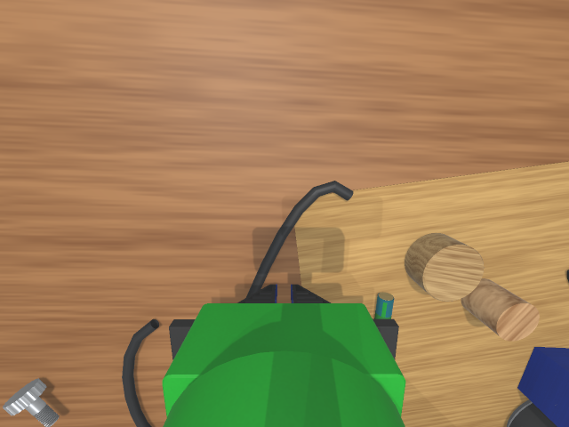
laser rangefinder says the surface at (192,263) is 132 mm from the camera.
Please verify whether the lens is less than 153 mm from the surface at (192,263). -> yes
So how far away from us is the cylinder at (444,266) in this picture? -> The camera is 119 mm from the cylinder at (444,266).
